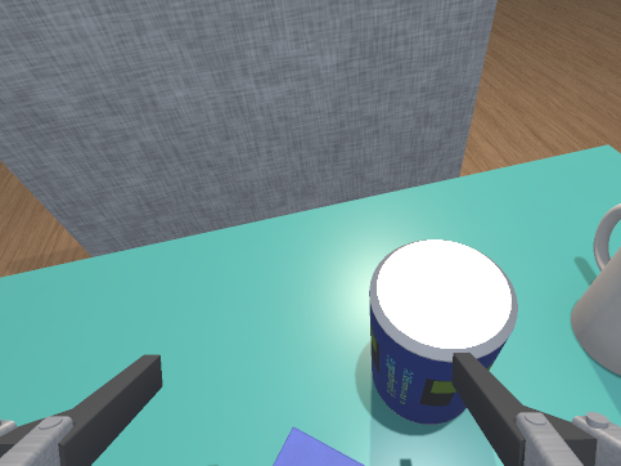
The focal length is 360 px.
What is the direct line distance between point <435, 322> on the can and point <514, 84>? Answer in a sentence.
My estimate is 2.445 m.
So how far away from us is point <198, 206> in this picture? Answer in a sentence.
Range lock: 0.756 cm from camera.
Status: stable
I think there's been a mix-up: it looks like 0.756 m, not 0.756 cm.
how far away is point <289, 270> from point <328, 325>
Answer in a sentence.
I'd say 0.07 m.
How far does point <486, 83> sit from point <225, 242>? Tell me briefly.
Just about 2.318 m.
